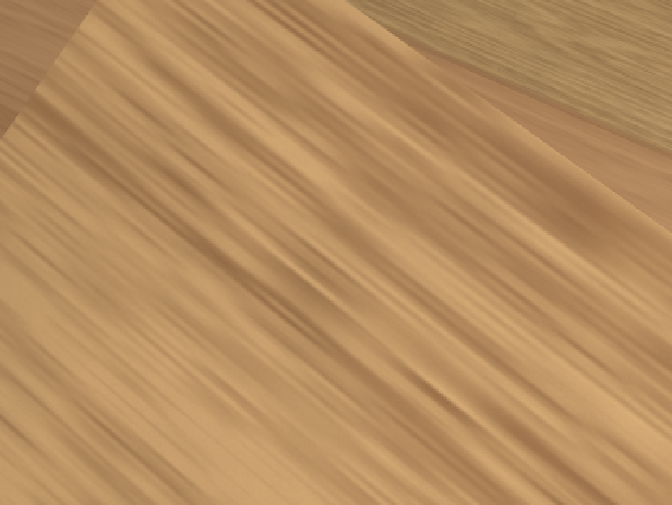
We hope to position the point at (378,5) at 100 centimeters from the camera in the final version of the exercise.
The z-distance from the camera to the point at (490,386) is 21.5 centimeters.
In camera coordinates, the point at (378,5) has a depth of 89.3 centimeters.
